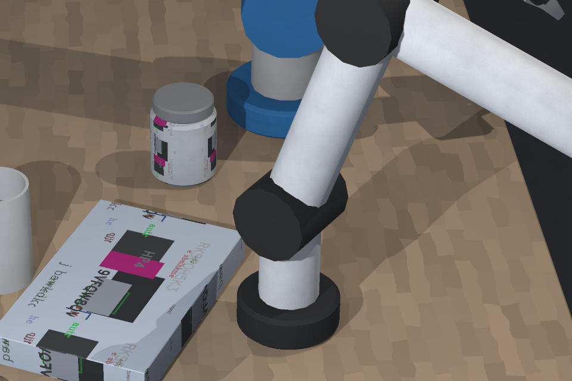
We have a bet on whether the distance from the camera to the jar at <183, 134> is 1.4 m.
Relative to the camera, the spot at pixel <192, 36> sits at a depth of 2.57 m.
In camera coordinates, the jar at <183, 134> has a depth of 2.25 m.
